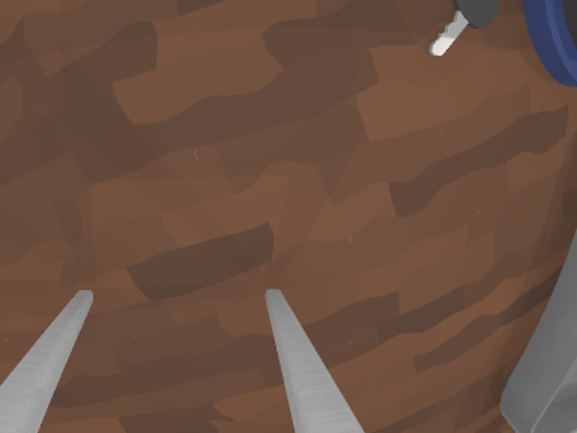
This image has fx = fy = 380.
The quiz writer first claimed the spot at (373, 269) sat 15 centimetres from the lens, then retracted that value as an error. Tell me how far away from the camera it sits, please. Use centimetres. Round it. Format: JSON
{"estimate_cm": 19}

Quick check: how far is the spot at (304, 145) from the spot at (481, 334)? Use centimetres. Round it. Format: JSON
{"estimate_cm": 18}

